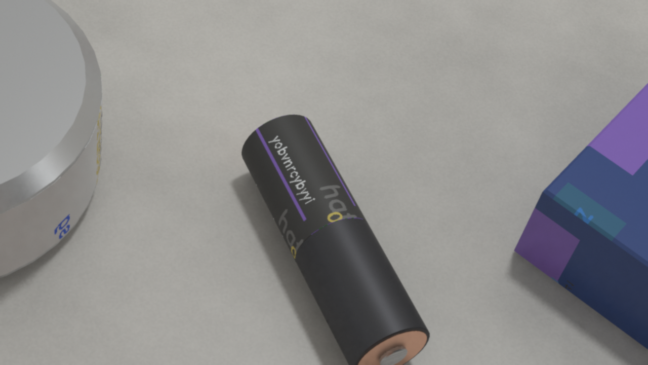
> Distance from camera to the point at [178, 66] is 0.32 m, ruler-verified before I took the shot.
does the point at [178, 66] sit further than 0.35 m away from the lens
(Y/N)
N
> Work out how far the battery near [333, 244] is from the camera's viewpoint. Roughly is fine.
0.27 m
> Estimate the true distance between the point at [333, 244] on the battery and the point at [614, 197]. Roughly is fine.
0.07 m
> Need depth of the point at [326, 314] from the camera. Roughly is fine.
0.27 m
